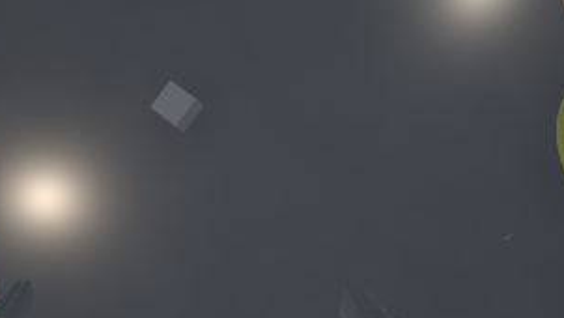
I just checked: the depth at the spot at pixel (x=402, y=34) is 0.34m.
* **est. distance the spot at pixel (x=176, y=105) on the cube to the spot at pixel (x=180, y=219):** 0.09m
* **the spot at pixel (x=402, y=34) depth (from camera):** 0.34m
